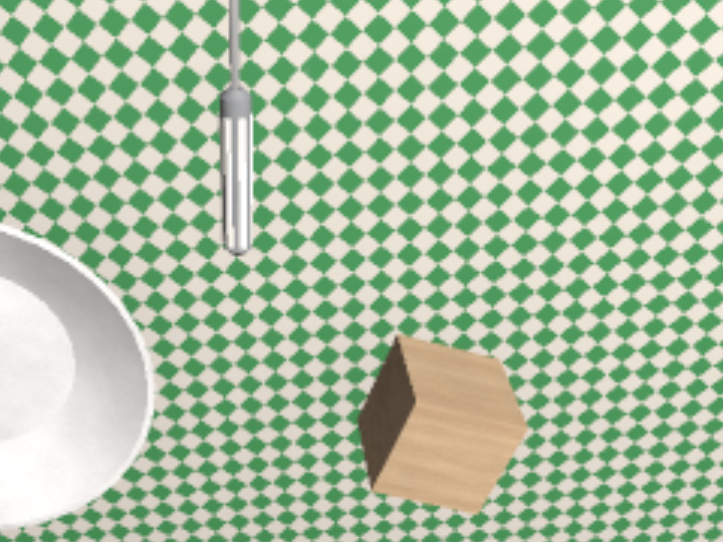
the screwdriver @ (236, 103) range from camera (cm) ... 38.9
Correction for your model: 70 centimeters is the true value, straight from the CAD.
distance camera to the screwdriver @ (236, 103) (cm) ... 70
